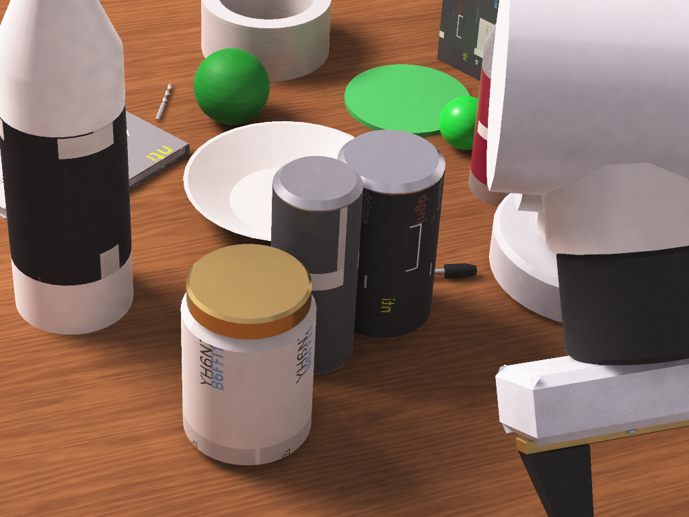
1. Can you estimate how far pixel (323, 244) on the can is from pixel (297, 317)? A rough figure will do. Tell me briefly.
roughly 7 centimetres
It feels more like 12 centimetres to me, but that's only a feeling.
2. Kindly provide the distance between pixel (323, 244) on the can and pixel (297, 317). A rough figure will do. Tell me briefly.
It's about 7 centimetres.
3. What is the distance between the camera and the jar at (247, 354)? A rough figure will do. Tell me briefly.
Depth: 90 centimetres.
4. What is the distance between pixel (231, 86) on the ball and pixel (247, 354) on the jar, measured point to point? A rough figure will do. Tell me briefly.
That's roughly 35 centimetres.
